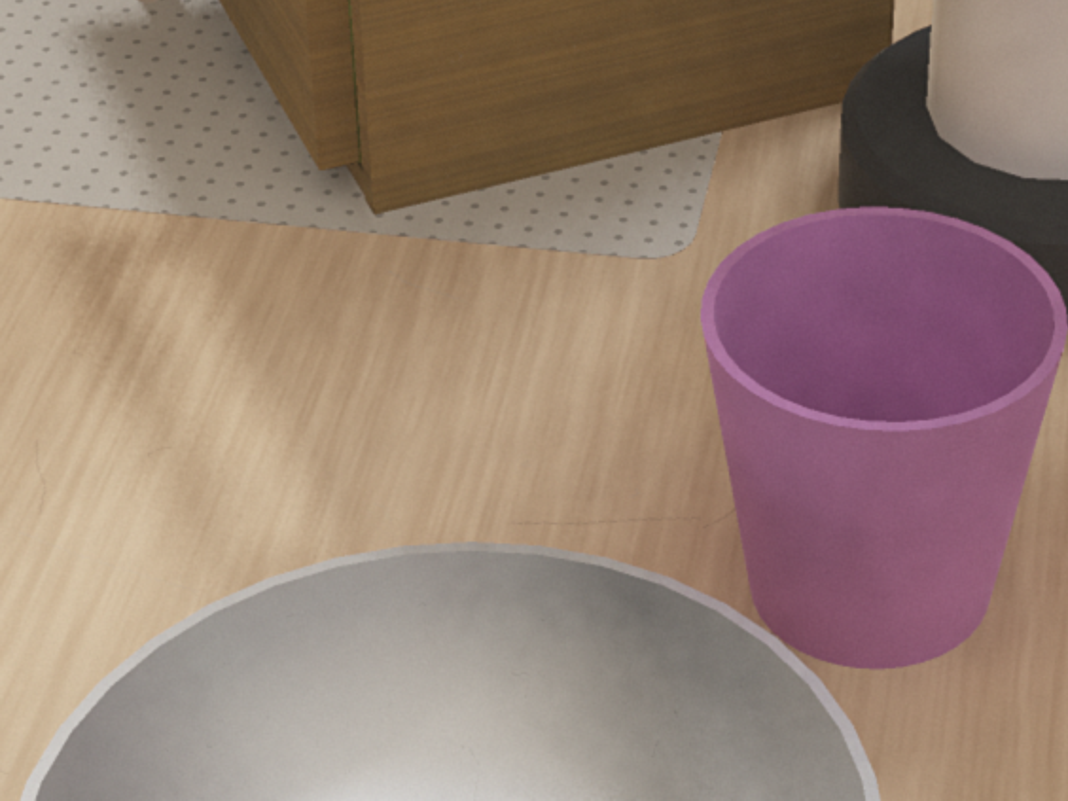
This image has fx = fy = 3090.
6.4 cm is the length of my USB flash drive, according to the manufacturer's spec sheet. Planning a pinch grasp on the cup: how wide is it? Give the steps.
Distance from the camera ≈ 70.9 cm
Opposite edges: (727, 464), (1045, 406)
Apparent span = sqrt((1045 - 727)^2 + (464 - 406)^2) = 323 px
Actual span = distance from the camera * apparent span / focal length = 70.9 * 323 / 3090 = 7.4 cm
